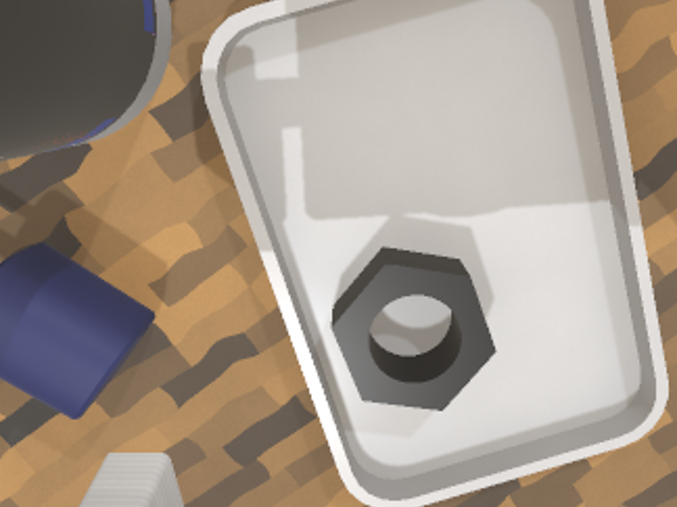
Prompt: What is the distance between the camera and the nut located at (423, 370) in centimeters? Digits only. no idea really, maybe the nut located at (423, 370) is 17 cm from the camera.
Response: 19.3

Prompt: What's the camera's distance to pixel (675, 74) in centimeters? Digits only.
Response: 18.9

